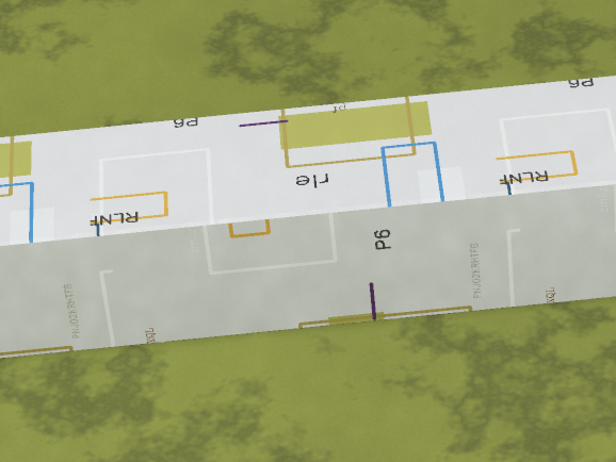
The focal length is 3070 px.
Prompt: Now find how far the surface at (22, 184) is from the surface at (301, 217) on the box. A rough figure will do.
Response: Straight line: 3 in.

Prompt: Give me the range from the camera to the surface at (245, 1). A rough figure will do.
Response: It's 36 in away.

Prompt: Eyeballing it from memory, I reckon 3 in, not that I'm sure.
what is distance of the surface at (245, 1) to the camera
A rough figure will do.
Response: About 36 in.

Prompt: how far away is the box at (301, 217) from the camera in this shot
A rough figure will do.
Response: 31 in, roughly.

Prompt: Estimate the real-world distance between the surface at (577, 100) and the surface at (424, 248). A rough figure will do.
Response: Around 2 in.

